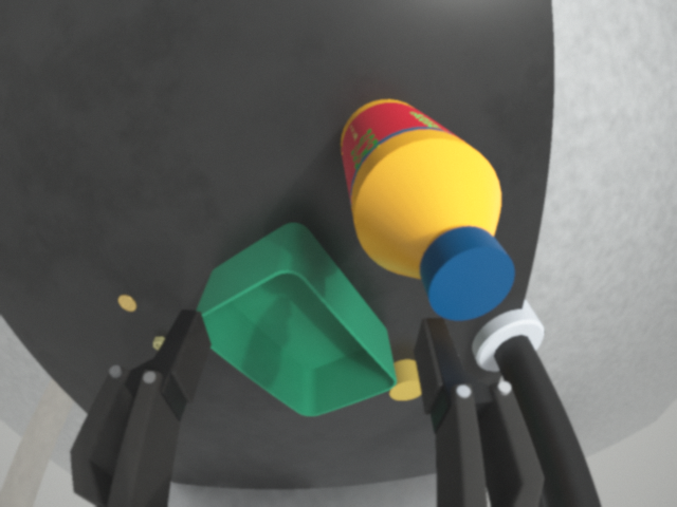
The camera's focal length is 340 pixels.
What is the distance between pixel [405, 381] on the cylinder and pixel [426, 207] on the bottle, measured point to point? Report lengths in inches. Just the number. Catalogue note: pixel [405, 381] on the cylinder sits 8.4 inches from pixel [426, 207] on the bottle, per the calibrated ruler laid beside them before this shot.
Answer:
8.4
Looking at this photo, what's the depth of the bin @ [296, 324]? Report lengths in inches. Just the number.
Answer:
9.7
